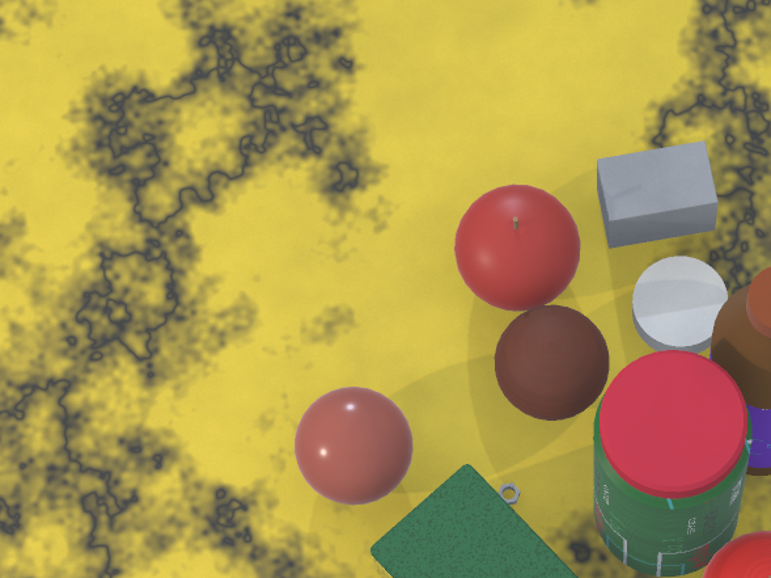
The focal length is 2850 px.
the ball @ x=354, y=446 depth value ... 1.4 metres
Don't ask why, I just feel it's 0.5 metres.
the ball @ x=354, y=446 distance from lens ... 1.4 metres
